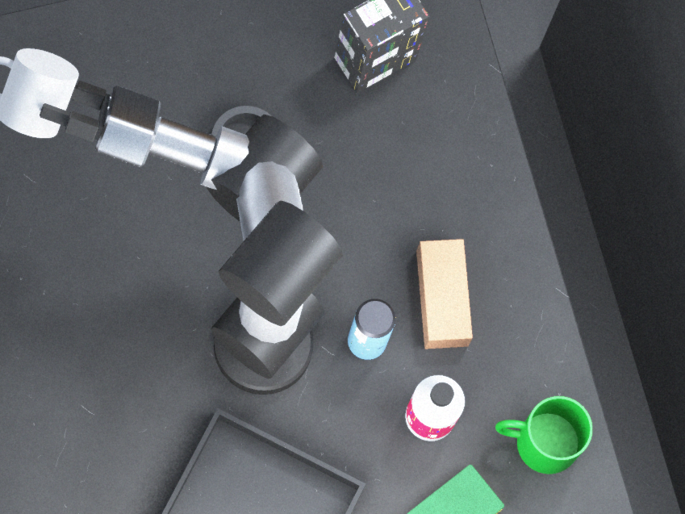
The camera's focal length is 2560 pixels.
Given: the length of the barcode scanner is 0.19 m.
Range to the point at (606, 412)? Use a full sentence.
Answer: The range from the camera to the point at (606, 412) is 4.26 m.
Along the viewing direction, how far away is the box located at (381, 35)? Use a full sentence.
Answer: Along the camera's viewing axis, the box located at (381, 35) is 3.41 m out.
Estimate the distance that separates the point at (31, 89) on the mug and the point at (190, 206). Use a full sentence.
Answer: A straight line from the point at (31, 89) on the mug to the point at (190, 206) would be 0.45 m long.
